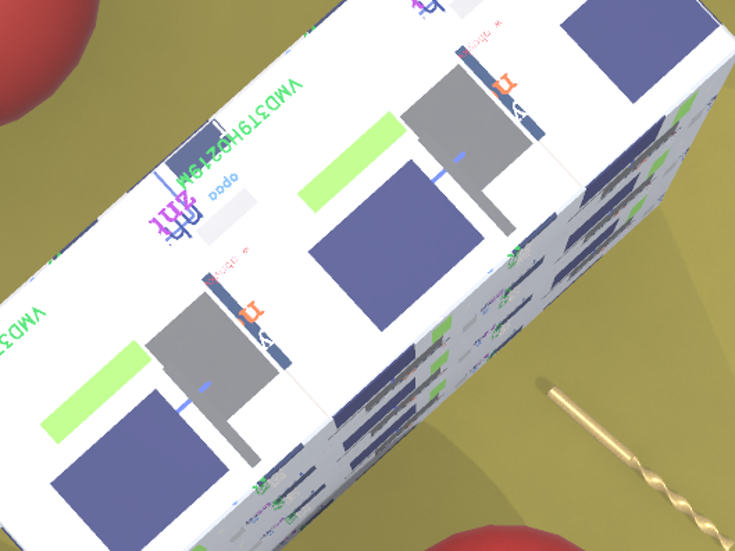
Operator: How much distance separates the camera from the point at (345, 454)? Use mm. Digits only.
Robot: 679
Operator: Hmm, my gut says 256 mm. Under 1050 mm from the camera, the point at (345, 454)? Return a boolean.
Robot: True
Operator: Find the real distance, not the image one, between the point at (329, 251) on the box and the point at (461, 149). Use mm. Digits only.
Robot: 33
